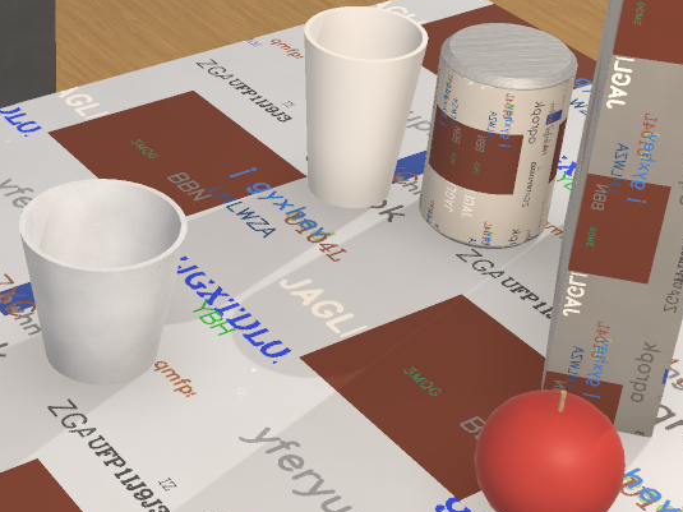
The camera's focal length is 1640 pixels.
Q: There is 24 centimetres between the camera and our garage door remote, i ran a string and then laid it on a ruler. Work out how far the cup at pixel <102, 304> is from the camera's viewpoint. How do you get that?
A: Physical size ~ 10.4 cm
Endpoints: (66, 377), (114, 179)
Size in pixels = sqrt((114 - 66)**2 + (377 - 179)**2) = 204 px
Distance from the camera = focal length * physical size / size in pixels = 1640 * 10.4 / 204 = 83.6 cm
